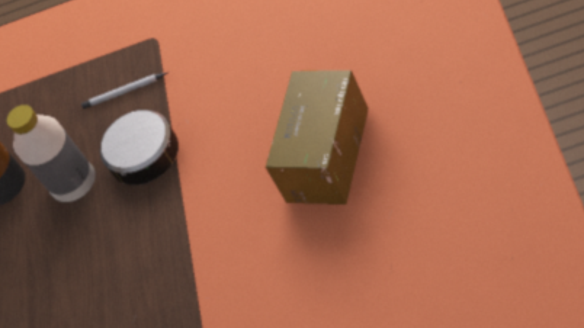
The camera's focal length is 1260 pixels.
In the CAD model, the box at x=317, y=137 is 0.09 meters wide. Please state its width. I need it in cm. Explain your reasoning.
True size = 9.0 cm (from the question)
No estimate is needed, so the answer is 9.0 cm.
